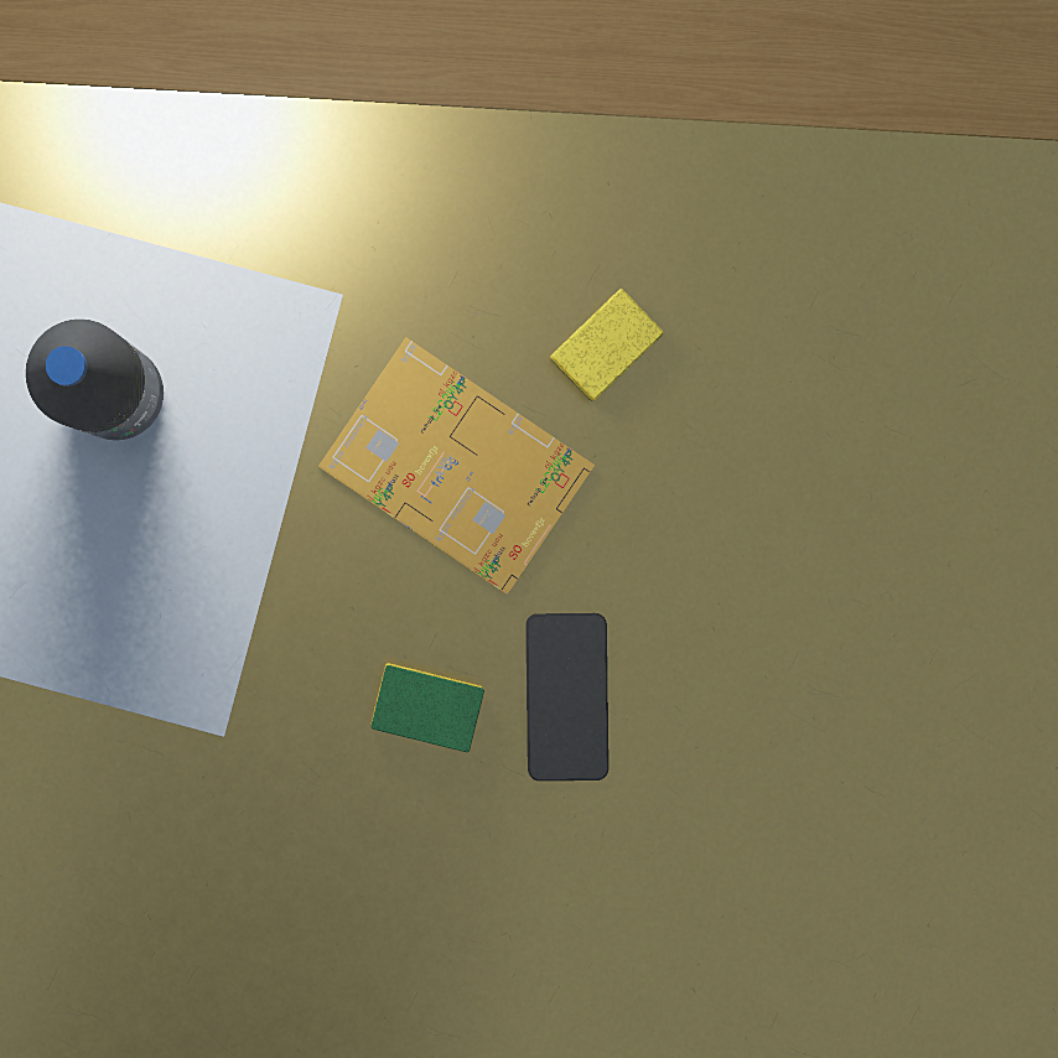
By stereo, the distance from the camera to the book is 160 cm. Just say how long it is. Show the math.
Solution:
Depth ≈ 160.0 cm (from the question)
Edge pixels: (361, 401), (550, 529)
Size in pixels = sqrt((550 - 361)^2 + (529 - 401)^2) = 228 px
Focal length ≈ 2050 px
Actual size = depth * size in pixels / focal length = 160.0 * 228 / 2050 = 17.8 cm
